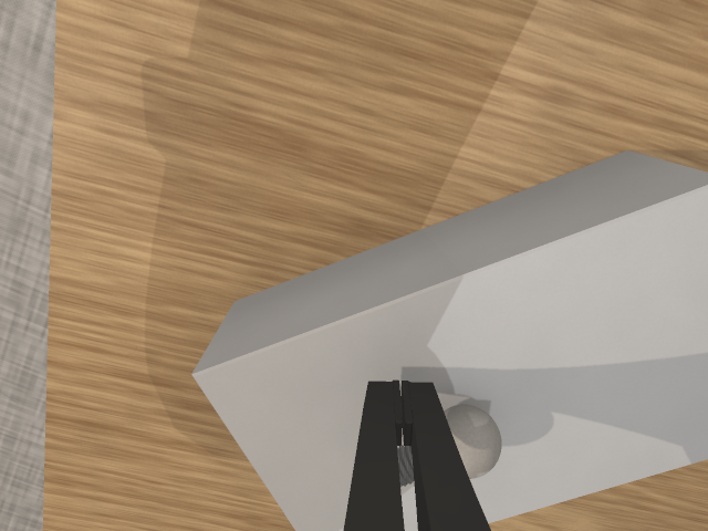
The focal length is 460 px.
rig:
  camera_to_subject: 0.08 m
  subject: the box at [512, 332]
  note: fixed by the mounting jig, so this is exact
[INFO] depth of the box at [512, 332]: 0.08 m
